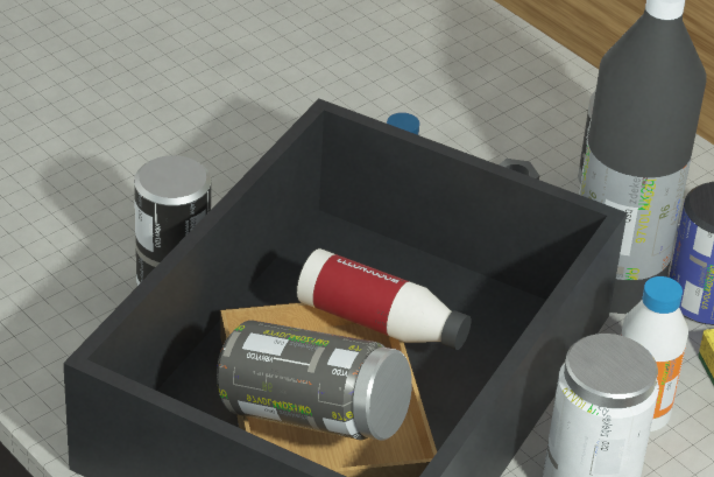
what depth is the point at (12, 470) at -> 2.64m
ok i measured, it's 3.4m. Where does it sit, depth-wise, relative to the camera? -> 3.4m
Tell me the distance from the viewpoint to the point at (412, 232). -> 2.36m
